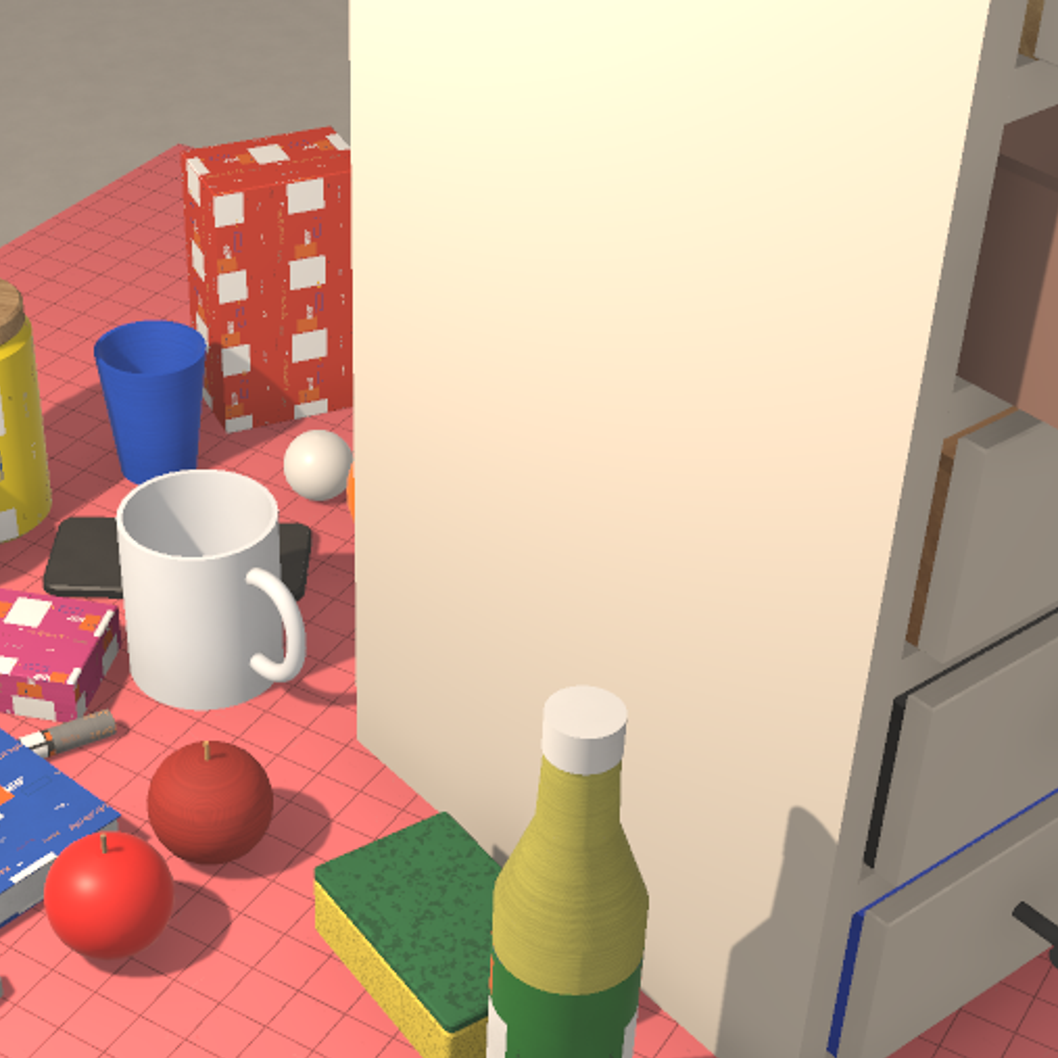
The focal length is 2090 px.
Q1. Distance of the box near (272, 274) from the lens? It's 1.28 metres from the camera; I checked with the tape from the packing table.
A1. 1.28 metres

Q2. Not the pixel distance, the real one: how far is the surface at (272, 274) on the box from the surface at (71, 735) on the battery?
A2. 0.349 metres

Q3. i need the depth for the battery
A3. 1.082 metres

